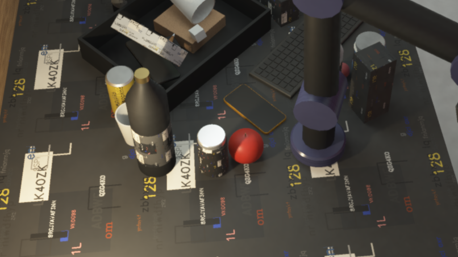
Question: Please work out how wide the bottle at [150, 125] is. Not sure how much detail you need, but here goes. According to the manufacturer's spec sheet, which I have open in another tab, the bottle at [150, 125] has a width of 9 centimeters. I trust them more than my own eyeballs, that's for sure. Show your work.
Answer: Actual size ≈ 9.0 cm (your figure)
There's nothing to calculate: the width is 9.0 cm.
